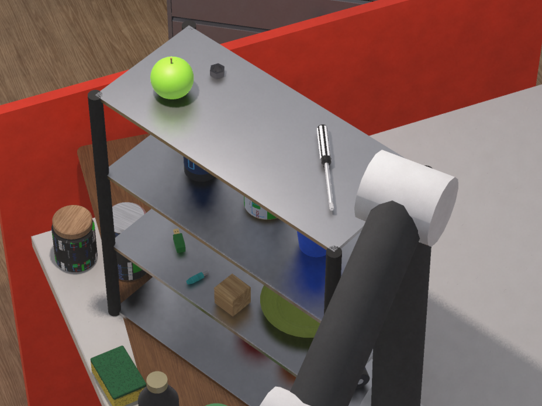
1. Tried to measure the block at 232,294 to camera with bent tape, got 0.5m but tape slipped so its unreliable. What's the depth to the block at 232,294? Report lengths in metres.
2.8m
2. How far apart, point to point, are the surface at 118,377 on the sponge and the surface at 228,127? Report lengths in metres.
0.5m
